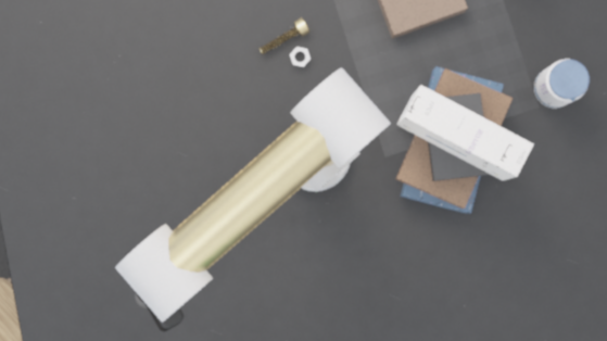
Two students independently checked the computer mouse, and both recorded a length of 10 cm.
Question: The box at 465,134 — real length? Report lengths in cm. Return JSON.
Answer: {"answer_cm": 21}

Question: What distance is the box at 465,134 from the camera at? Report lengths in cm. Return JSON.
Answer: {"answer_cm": 238}

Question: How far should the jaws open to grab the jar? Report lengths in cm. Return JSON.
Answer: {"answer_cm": 7}

